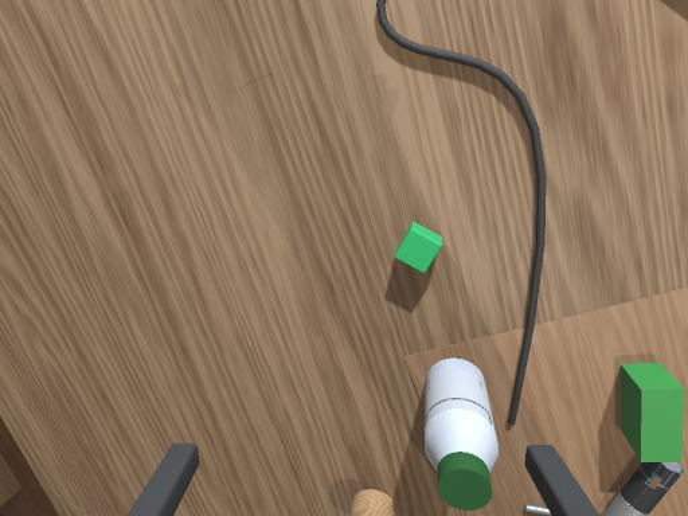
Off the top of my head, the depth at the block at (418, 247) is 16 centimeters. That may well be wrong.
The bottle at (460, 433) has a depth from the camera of 24.7 centimeters.
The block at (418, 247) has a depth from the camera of 27.5 centimeters.
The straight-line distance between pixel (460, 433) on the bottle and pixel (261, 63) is 27.8 centimeters.
